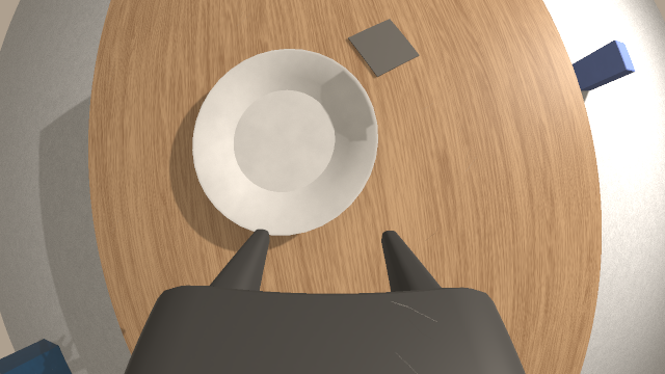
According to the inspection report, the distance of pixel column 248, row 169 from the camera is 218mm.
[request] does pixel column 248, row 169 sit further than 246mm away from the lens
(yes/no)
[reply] no
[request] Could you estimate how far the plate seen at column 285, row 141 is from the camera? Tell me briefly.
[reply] 217mm.
